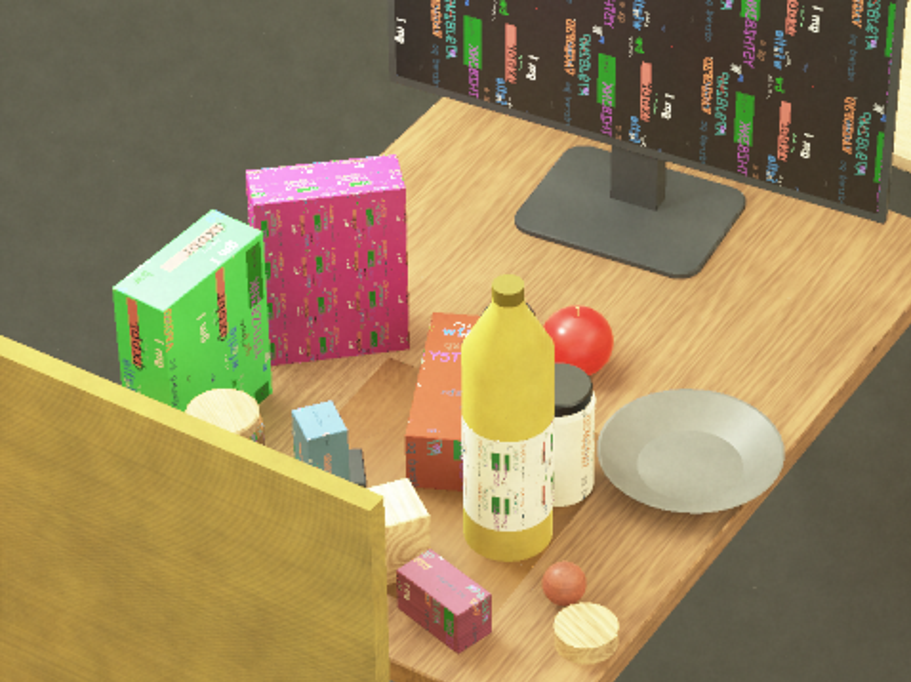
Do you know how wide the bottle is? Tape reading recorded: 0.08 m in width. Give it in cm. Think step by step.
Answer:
Real size ≈ 8.0 cm, as given
Answer: 8.0 cm
